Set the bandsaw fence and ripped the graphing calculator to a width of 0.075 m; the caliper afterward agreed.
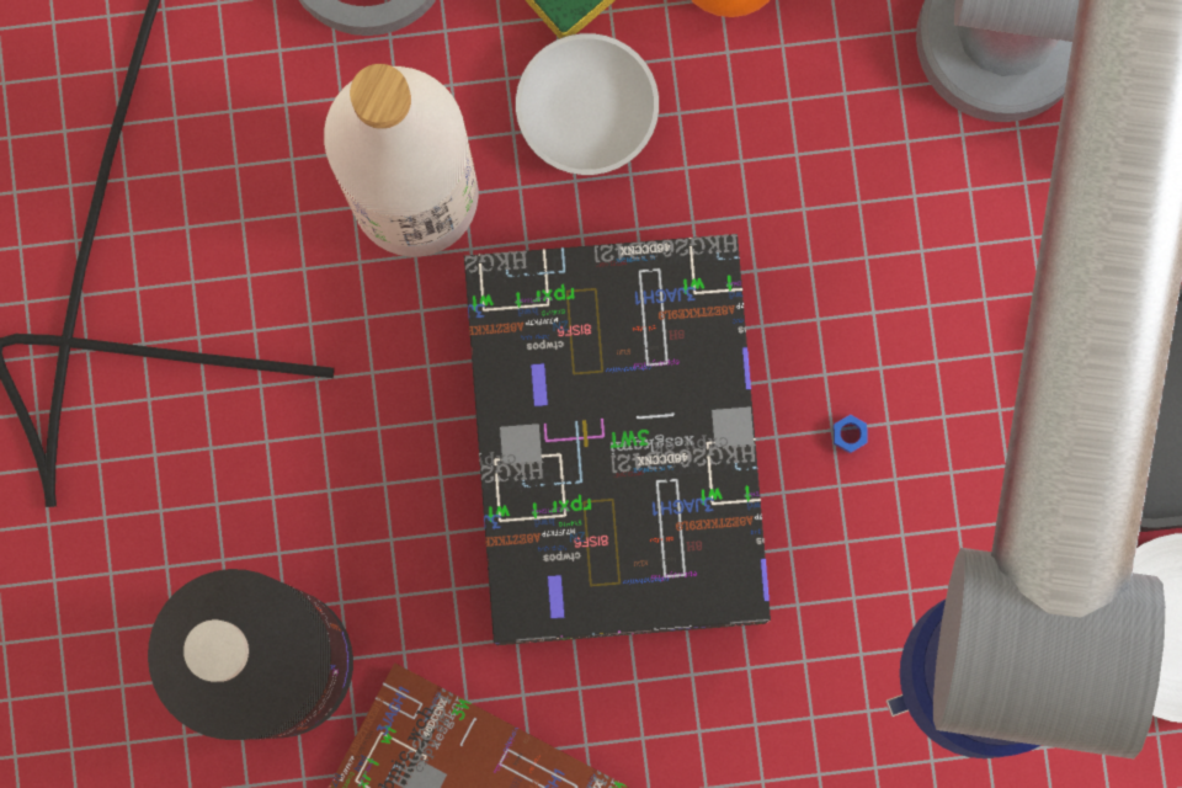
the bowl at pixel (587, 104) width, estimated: 0.08 m
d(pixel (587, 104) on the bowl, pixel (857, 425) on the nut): 0.25 m
